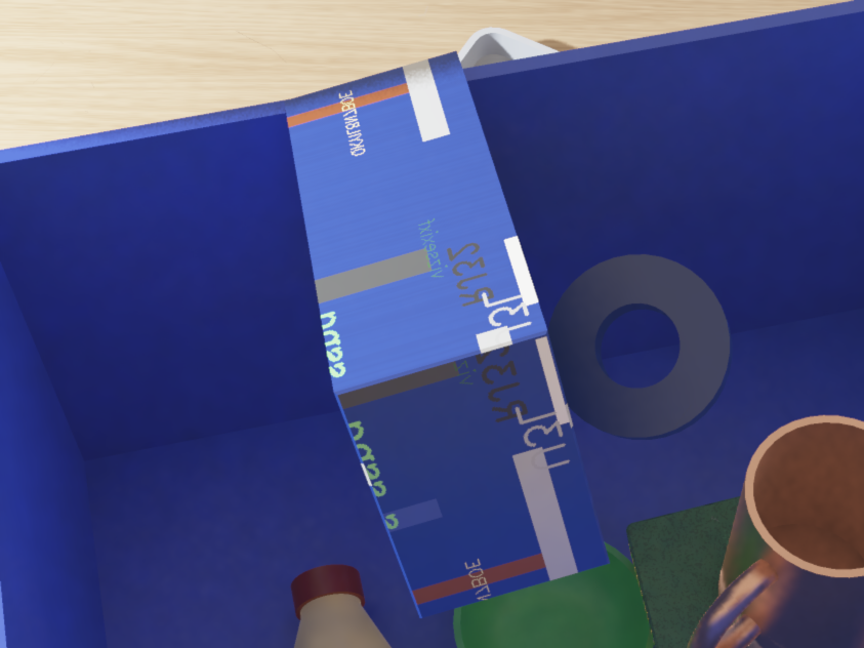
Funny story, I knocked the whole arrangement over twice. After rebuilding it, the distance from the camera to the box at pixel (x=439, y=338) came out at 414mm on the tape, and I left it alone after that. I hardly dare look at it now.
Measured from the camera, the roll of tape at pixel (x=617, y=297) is 513mm away.
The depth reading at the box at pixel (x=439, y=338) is 414mm.
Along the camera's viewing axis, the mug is 553mm out.
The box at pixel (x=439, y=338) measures 49mm across.
